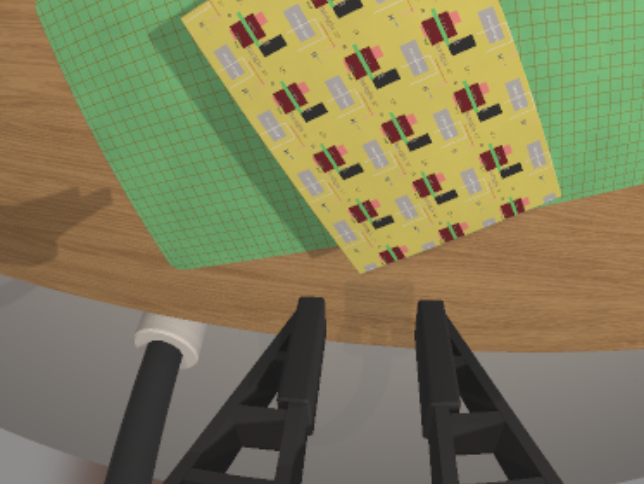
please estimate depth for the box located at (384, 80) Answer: 27.6 cm.
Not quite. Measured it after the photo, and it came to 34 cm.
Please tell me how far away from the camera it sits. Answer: 34 cm.
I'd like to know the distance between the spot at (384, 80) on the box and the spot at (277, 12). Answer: 10 cm.
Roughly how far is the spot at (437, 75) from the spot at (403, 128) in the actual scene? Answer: 5.5 cm.
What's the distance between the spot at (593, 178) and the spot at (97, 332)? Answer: 296.2 cm.
